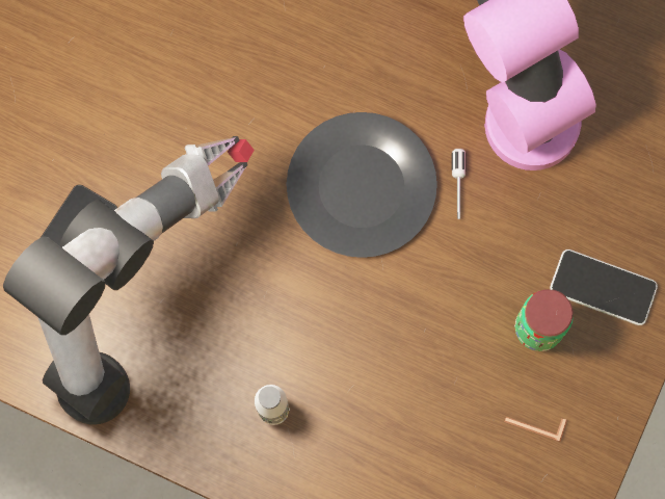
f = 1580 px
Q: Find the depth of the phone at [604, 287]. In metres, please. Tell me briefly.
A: It's about 2.31m away.
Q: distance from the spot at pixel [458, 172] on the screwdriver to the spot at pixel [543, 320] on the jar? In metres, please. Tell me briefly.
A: About 0.28m apart.
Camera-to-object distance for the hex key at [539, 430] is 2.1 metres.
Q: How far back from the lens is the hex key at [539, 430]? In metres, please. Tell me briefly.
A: Depth: 2.1m.
